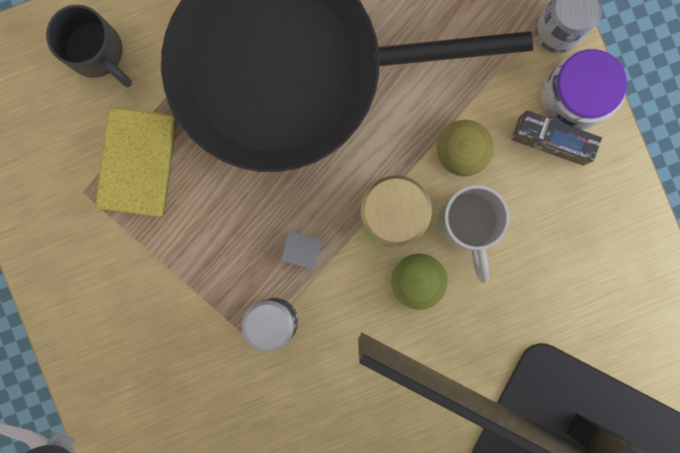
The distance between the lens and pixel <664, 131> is 2.2 meters.
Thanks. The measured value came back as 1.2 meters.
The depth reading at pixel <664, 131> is 1.2 meters.
